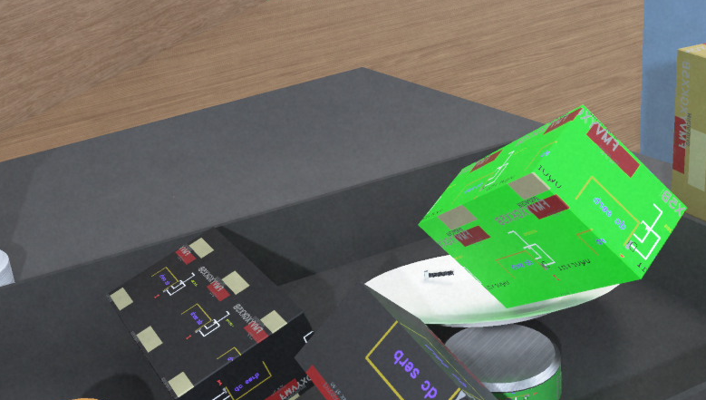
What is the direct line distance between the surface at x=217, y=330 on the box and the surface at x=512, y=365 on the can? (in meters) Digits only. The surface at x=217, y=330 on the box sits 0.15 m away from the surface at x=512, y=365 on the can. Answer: 0.15
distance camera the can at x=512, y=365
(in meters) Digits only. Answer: 0.483
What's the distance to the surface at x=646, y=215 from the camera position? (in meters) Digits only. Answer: 0.432
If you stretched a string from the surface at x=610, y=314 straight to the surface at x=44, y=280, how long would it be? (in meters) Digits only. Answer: 0.332
